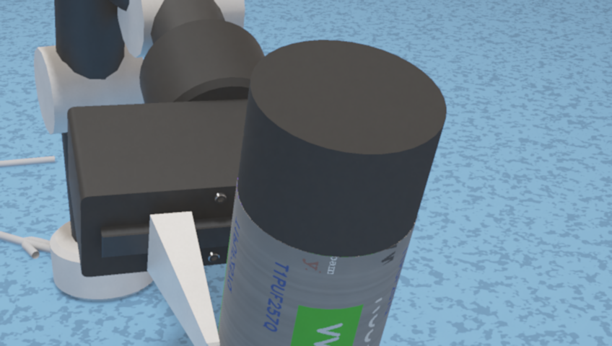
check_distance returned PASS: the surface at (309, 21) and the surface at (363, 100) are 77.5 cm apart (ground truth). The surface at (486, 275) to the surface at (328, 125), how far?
31.6 cm

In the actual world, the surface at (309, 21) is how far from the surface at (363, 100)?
77.5 cm

